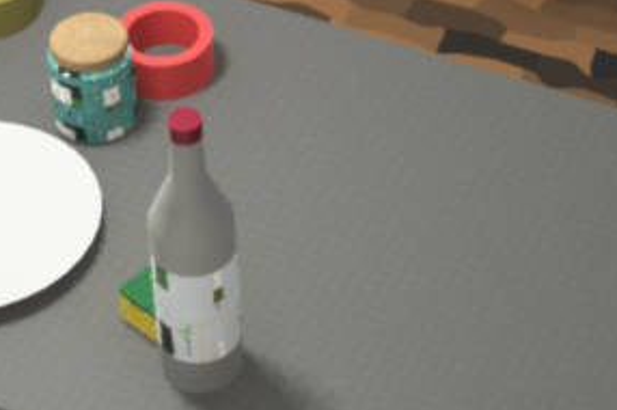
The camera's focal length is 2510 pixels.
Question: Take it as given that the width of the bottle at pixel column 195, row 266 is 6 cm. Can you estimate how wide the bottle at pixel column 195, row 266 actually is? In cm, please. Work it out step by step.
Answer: Physical size ≈ 6.0 cm (as stated)
So the width is 6.0 cm.
